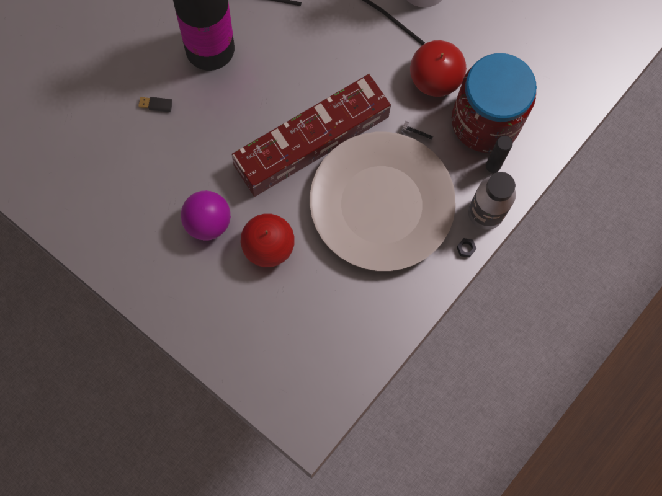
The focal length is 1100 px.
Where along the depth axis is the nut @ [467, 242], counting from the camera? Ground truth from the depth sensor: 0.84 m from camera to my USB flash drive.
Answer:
roughly 1.27 m
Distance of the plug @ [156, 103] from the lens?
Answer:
roughly 1.31 m
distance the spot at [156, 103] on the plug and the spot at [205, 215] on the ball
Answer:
roughly 0.17 m
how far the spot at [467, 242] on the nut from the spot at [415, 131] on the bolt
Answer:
roughly 0.15 m
